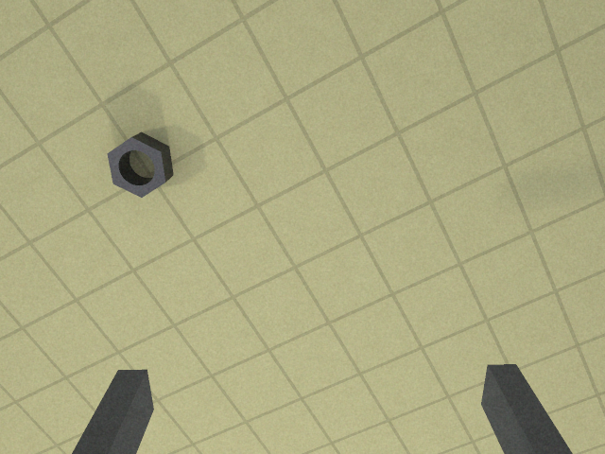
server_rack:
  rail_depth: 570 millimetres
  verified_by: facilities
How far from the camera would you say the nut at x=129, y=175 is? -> 178 millimetres.
